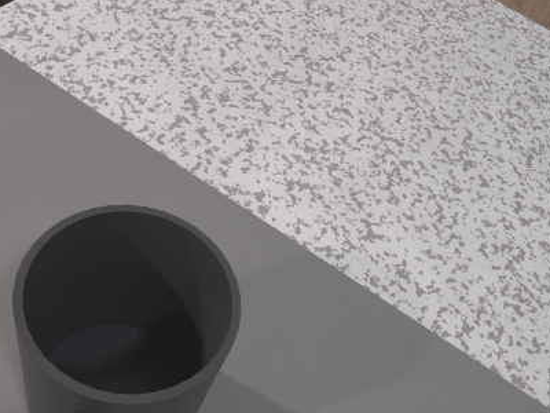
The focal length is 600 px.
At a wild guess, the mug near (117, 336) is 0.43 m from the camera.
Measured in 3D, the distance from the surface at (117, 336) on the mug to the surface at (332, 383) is 0.109 m.
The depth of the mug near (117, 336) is 0.275 m.
